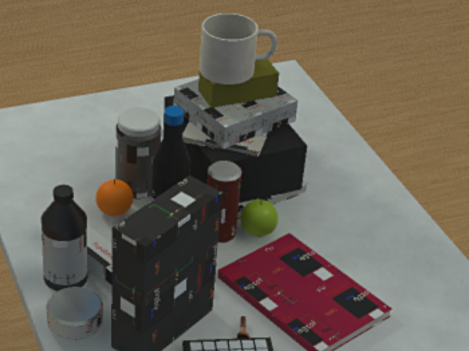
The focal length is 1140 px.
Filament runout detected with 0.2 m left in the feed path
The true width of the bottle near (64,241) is 0.07 m.
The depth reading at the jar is 1.88 m.
